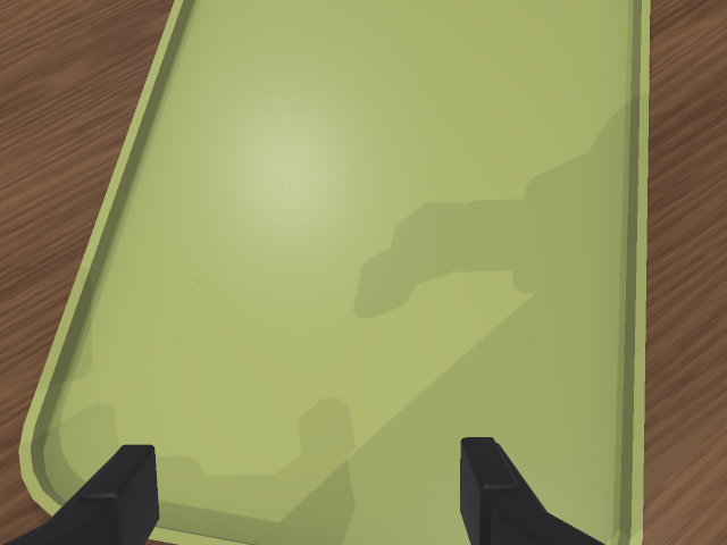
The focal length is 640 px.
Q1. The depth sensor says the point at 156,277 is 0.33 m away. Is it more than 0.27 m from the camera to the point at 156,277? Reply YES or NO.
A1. YES

